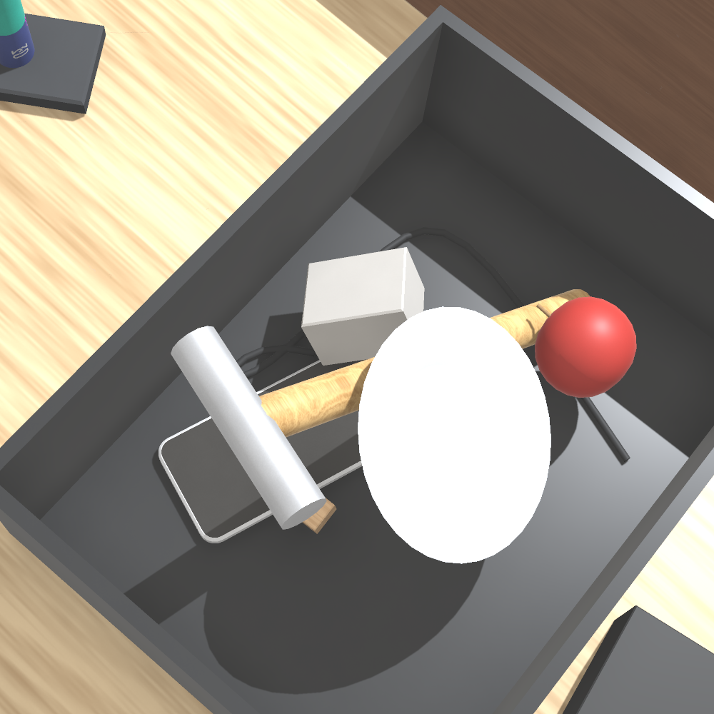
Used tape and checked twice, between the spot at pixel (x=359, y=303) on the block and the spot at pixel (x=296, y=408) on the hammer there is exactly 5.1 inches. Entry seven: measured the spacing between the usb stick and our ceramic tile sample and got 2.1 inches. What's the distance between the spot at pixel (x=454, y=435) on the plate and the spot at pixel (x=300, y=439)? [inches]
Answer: 4.6
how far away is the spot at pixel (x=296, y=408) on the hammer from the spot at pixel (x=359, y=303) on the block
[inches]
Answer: 5.1
